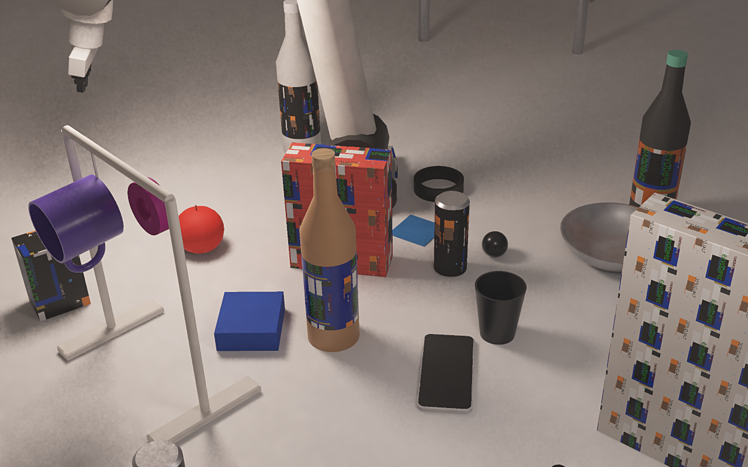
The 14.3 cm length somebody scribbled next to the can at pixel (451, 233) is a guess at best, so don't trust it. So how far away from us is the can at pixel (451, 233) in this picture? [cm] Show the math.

Actual span: about 14.0 cm
Edge pixels: (450, 277), (452, 191)
Span in pixels = sqrt((452 - 450)^2 + (277 - 191)^2) = 86 px
Focal length: about 920 px
Distance from the camera = focal length * actual span / span in pixels = 920 * 14.0 / 86 = 149.8 cm
